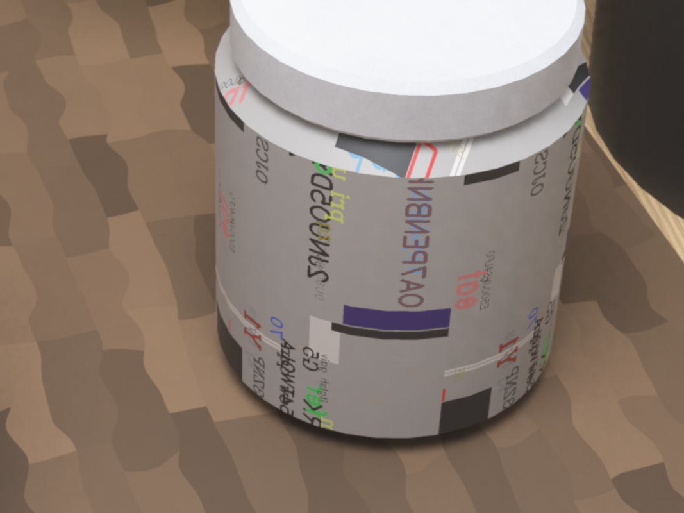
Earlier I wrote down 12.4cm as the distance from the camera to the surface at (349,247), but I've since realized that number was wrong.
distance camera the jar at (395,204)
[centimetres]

The camera is 37.6 centimeters from the jar at (395,204).

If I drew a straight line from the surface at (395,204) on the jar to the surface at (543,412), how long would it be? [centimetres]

I get 8.5 centimeters.

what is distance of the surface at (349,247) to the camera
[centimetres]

About 38.5 centimeters from the camera.

